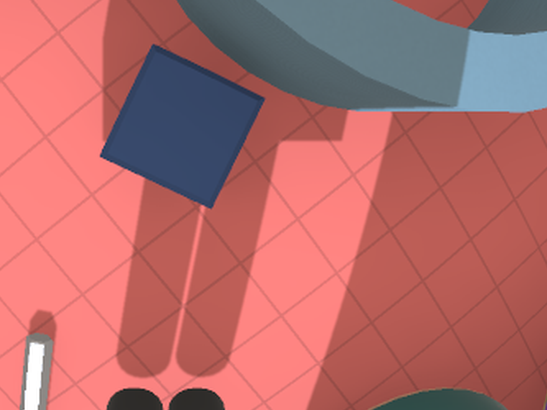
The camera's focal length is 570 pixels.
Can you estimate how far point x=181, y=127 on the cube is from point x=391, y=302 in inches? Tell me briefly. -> It's about 2.6 inches.
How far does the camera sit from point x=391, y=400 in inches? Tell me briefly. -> 5 inches, roughly.
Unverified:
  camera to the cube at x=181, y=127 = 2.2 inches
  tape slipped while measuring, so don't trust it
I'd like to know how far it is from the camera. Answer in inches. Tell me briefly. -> About 3.6 inches.
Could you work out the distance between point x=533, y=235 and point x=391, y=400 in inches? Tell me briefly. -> 2.1 inches
